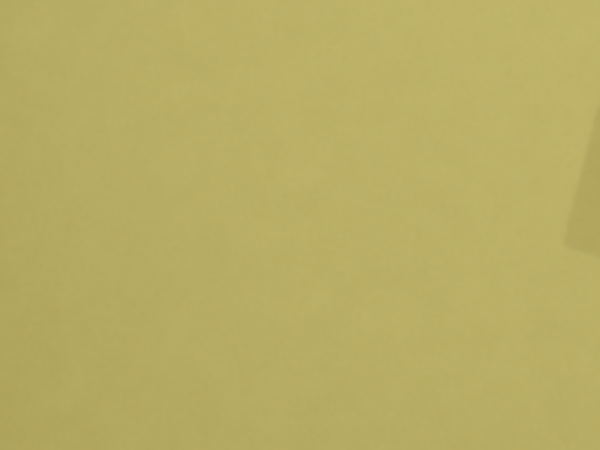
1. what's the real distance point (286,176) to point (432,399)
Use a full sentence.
Point (286,176) and point (432,399) are 10.9cm apart.
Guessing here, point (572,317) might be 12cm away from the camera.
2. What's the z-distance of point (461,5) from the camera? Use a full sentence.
The camera is separated from point (461,5) by 61cm.
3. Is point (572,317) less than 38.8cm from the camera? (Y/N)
N
